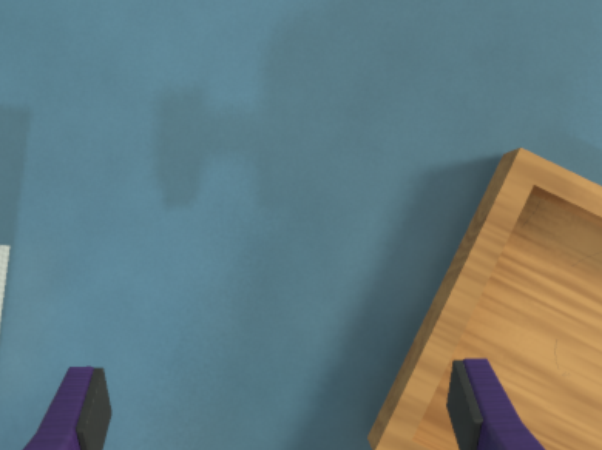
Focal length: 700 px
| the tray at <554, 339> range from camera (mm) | 207 |
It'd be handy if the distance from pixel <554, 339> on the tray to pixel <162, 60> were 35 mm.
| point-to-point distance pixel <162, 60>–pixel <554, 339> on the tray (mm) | 143 |
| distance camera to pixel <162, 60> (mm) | 209 |
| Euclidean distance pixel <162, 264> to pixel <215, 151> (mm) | 37 |
